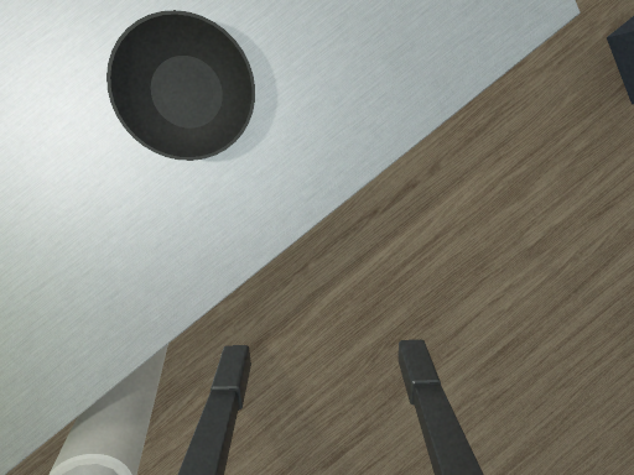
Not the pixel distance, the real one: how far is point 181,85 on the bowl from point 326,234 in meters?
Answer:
about 1.068 m
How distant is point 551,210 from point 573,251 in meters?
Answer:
about 0.229 m
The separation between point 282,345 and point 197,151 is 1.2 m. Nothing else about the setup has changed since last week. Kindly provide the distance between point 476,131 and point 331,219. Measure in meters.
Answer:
about 0.602 m
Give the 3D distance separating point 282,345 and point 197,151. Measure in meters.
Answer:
1.2 m
